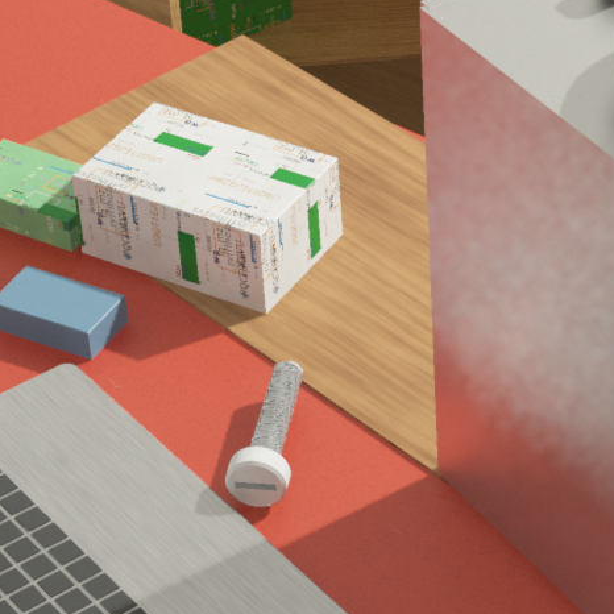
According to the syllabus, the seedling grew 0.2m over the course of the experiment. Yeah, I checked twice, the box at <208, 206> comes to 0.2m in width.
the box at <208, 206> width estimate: 0.2m.
